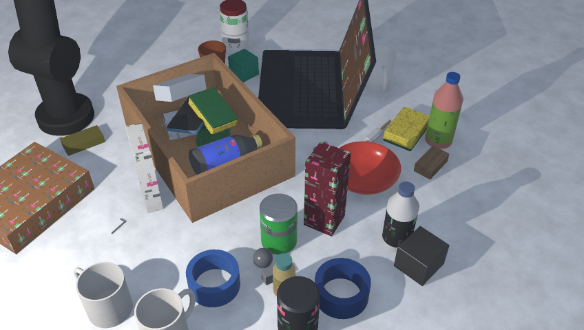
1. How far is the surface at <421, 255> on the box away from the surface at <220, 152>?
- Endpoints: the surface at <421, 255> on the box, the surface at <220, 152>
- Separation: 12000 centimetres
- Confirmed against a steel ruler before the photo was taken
About 47.7 centimetres, going by the photo. Is 12000 centimetres a typo?
